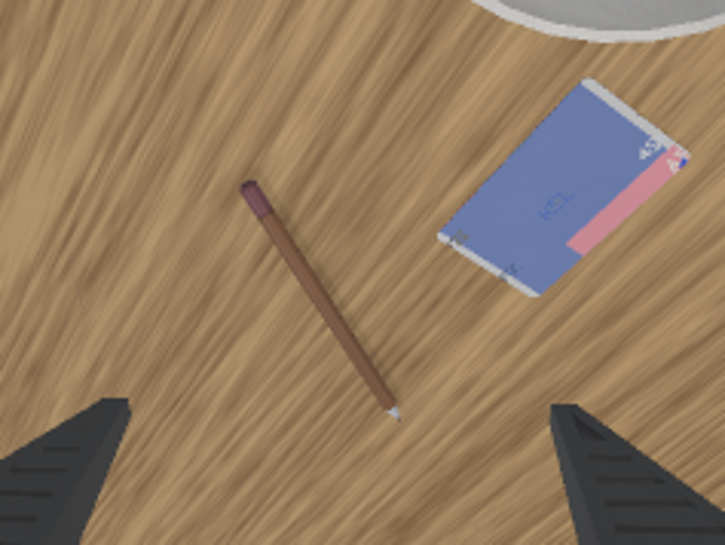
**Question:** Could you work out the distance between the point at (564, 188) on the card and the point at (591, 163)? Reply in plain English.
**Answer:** The 3D distance between the point at (564, 188) on the card and the point at (591, 163) comes to 14 mm.

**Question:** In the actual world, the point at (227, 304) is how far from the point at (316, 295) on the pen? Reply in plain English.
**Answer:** Going straight from the point at (316, 295) on the pen to the point at (227, 304) covers 43 mm.

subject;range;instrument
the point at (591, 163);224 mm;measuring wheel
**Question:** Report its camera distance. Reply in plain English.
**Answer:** Seen from the camera, the point at (591, 163) lies at a depth of 224 mm.

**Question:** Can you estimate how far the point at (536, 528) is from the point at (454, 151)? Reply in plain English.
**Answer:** The vector from the point at (454, 151) to the point at (536, 528) has a length of 233 mm.

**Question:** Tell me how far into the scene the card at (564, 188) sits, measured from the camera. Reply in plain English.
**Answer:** The card at (564, 188) is at a depth of 231 mm.

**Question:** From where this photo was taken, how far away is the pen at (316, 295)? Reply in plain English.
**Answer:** The pen at (316, 295) is at a depth of 263 mm.

